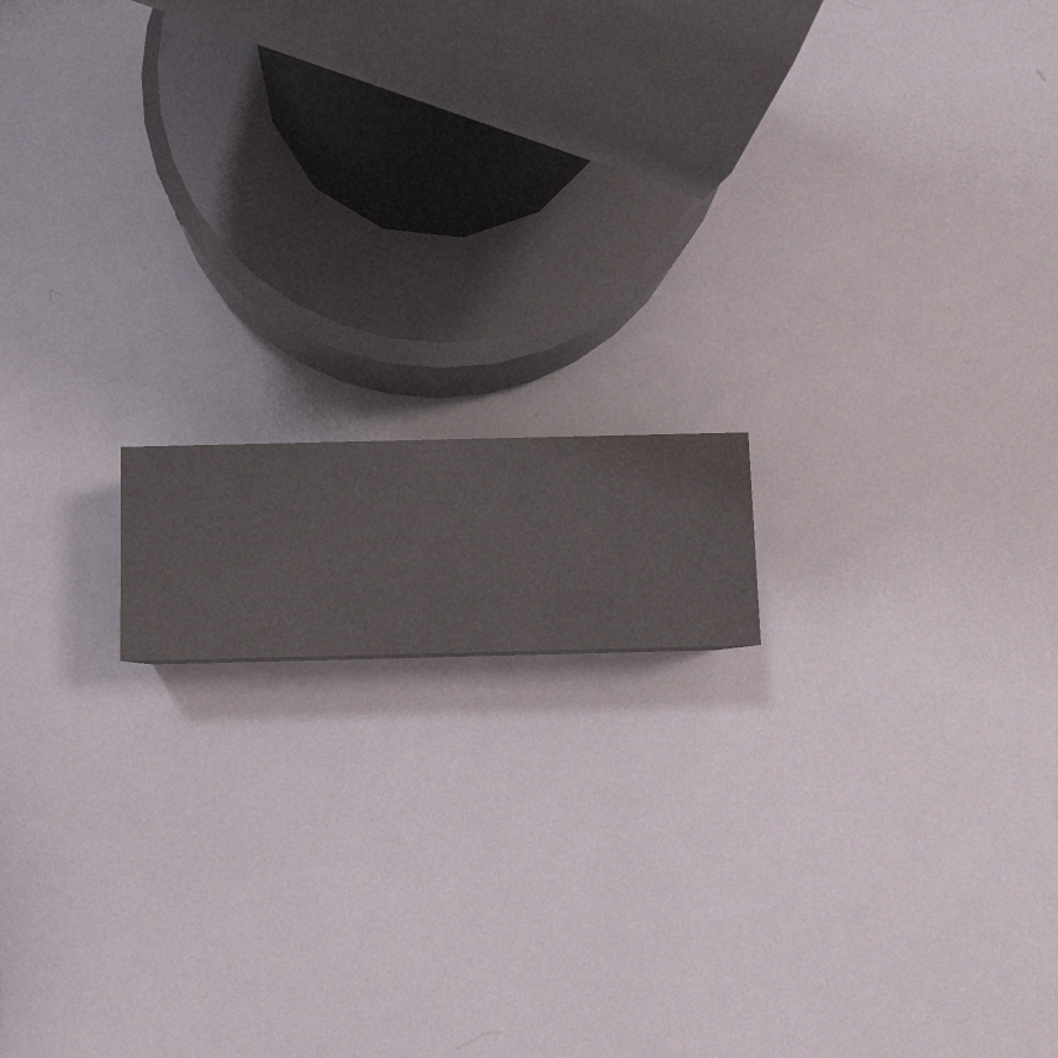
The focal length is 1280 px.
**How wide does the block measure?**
Width-wise, the block comes in at 42mm.

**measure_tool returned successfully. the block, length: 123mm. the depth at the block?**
Measured from the camera, the block is 248mm away.

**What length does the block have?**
The true length of the block, not its pixel size, is 123mm.

